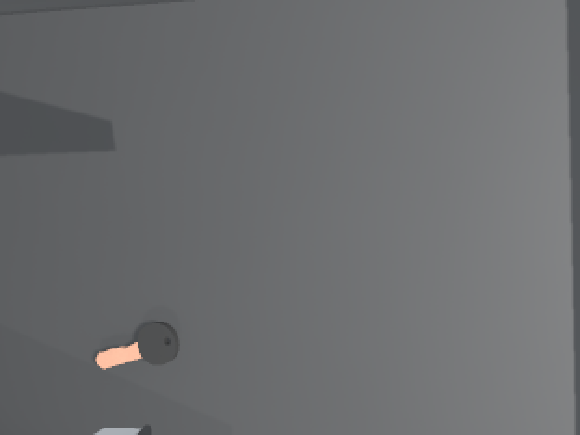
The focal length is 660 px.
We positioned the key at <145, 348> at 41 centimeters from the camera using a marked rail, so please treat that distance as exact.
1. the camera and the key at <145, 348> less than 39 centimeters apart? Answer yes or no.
No
